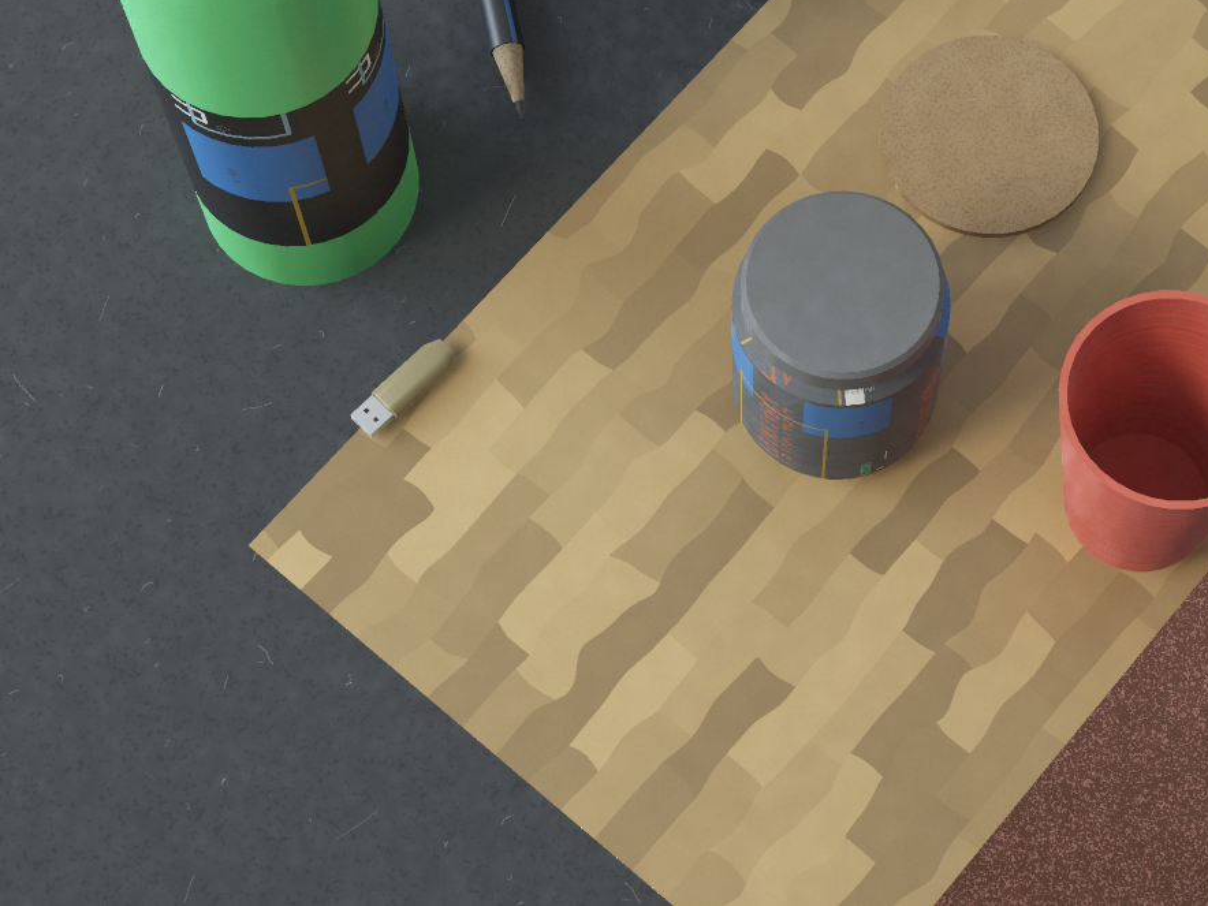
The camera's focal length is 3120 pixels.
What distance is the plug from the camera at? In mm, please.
Approx. 1226 millimetres
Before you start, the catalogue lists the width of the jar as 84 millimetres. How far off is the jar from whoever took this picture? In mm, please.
Approx. 1209 millimetres
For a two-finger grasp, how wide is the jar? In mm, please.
84 millimetres
